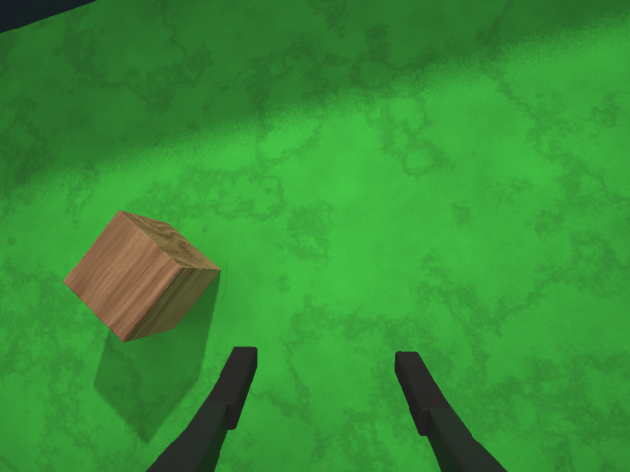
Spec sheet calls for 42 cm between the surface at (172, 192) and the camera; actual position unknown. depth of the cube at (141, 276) 15.1 cm
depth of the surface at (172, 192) 19.8 cm
